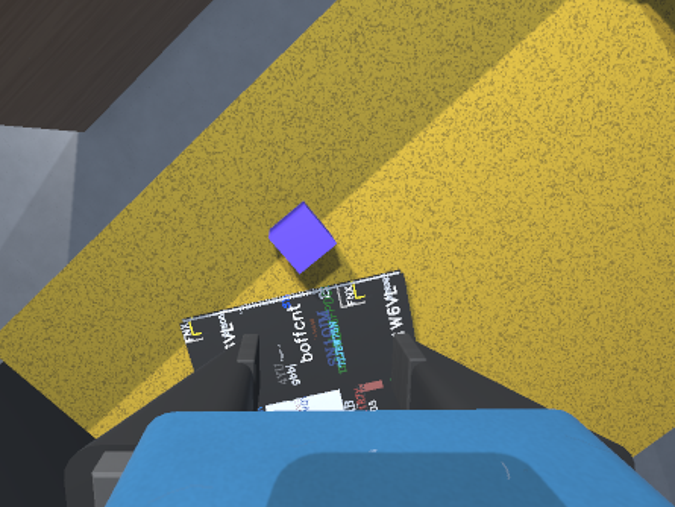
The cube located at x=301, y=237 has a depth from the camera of 33cm.
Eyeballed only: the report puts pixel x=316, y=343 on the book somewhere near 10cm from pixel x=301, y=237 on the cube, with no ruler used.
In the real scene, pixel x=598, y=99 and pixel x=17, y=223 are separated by 120cm, point to point.
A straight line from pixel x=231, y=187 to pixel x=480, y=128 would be 21cm long.
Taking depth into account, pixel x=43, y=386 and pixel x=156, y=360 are 11cm apart.
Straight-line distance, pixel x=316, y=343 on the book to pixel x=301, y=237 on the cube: 11cm.
